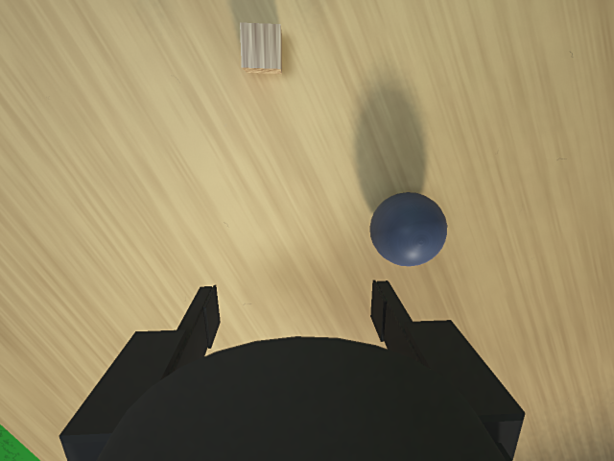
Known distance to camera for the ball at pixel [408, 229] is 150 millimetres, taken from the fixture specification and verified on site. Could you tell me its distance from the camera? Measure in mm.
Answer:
150 millimetres
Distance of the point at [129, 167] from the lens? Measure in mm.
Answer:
171 millimetres
